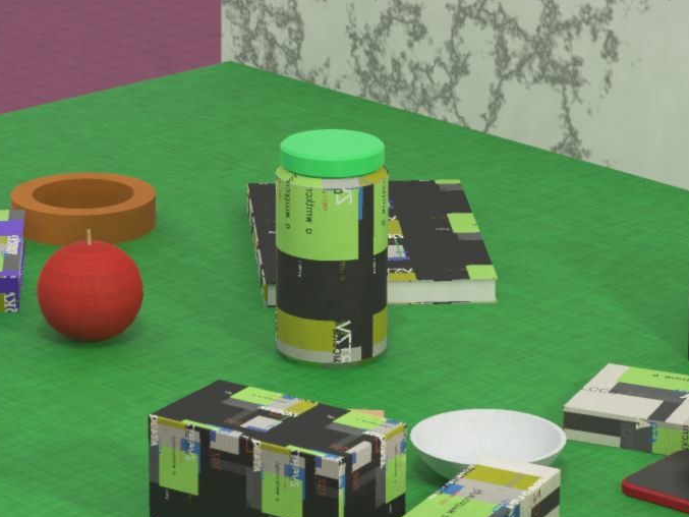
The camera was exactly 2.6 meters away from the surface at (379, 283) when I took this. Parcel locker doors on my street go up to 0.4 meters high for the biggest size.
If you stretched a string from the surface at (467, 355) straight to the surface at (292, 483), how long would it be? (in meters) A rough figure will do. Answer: 0.5 meters
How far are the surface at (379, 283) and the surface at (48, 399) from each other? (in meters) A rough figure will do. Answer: 0.3 meters
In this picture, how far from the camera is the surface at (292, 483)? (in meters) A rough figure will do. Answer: 2.2 meters
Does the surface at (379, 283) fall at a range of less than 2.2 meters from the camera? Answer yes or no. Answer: no
